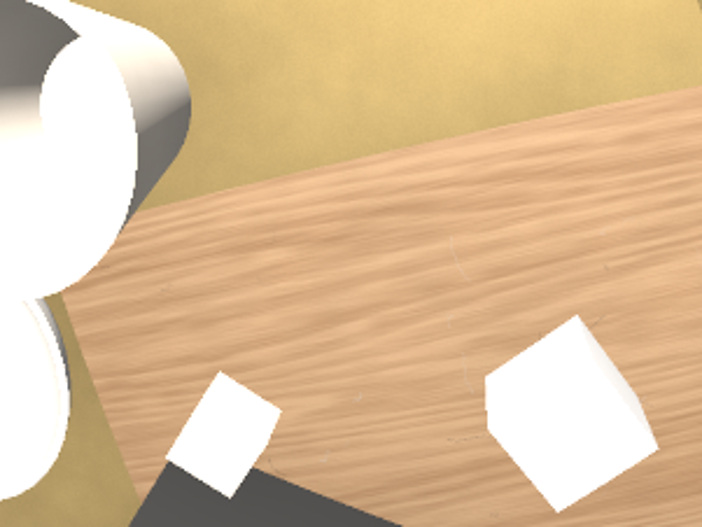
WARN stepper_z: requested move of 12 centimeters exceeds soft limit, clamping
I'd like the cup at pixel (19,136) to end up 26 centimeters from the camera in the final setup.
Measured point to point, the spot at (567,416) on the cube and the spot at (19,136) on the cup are 19 centimeters apart.
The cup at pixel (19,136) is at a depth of 27 centimeters.
